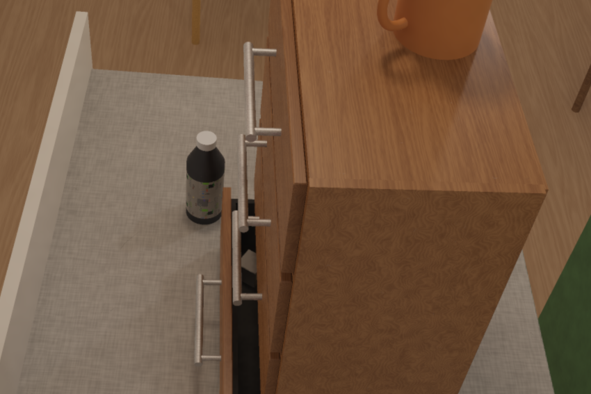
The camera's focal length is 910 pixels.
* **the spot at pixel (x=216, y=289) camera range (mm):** 1372
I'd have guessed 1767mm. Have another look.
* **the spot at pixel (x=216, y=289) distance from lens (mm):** 1372
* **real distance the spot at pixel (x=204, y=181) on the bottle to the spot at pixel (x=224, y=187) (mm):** 64
